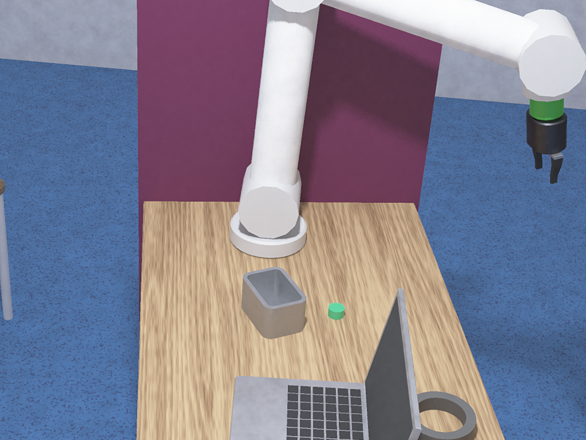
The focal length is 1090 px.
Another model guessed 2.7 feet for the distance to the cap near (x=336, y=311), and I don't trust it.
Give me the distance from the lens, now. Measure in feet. 6 feet
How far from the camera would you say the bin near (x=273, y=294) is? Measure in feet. 6.1 feet
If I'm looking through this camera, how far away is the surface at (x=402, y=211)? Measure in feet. 7.1 feet
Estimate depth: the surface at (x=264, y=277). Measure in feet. 6 feet
